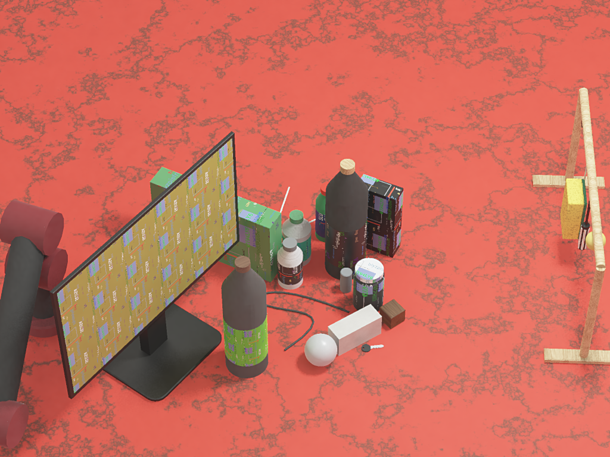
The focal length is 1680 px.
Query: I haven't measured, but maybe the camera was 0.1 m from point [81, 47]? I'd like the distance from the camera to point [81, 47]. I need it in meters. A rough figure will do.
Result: 4.1 m.
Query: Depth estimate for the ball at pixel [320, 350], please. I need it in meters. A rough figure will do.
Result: 3.4 m.
